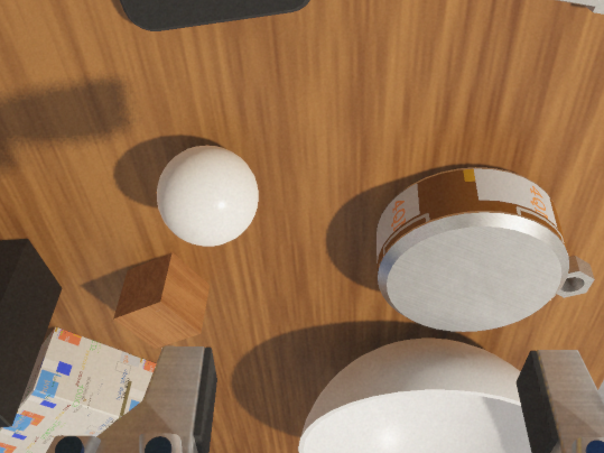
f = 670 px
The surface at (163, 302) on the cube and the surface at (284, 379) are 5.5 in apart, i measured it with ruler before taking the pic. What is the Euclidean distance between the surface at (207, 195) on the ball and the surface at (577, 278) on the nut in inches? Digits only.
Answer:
7.8
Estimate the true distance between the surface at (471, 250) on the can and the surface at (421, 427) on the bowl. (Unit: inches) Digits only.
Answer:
8.2
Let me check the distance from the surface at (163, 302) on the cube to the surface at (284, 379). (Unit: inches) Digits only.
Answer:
5.5
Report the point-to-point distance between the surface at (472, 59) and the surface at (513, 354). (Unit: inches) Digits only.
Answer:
8.5
